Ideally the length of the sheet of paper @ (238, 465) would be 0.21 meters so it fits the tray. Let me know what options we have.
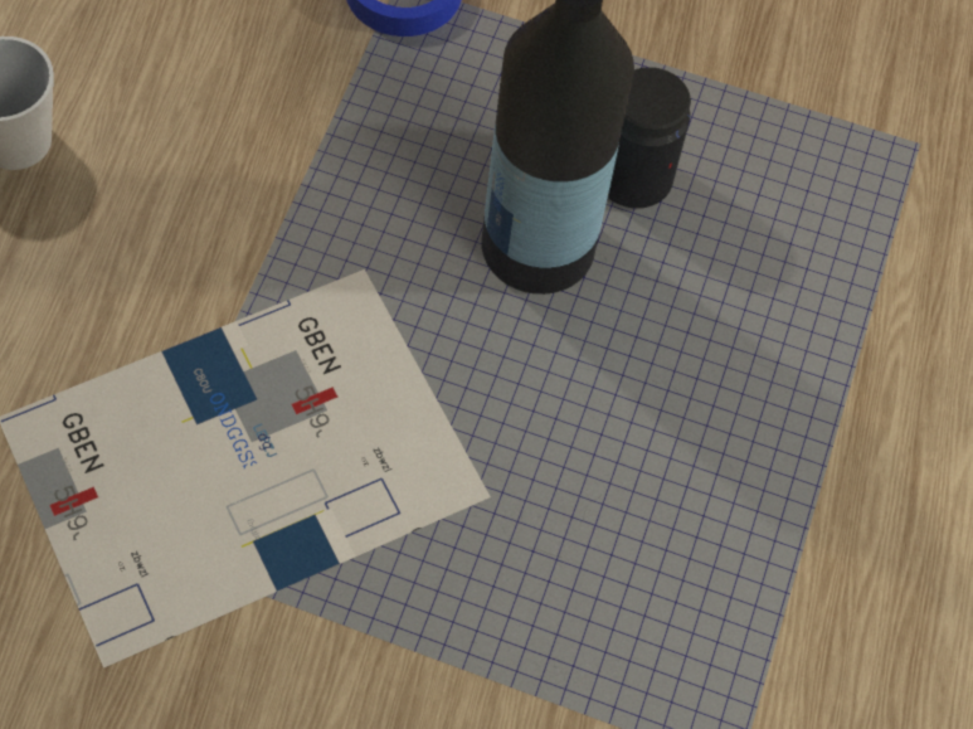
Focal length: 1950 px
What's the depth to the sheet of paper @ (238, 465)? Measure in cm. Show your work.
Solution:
Real size: about 29.7 cm
Edge pixels: (50, 542), (425, 378)
Size in pixels = sqrt((425 - 50)^2 + (542 - 378)^2) = 409 px
Depth = focal length * real size / size in pixels = 1950 * 29.7 / 409 = 141.6 cm
